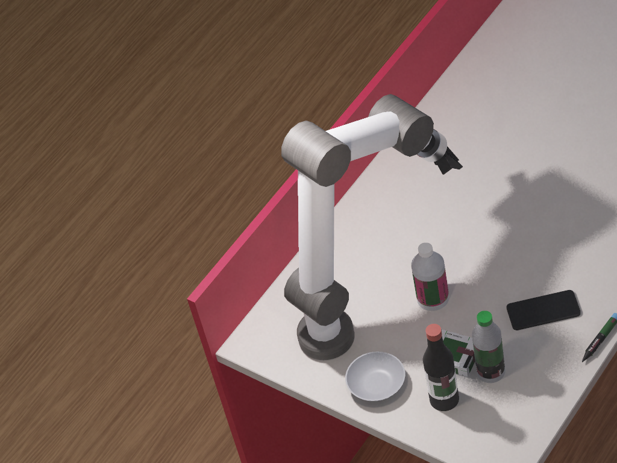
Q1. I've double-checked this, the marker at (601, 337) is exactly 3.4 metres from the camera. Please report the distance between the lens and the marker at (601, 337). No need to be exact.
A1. The depth is 3.4 metres.

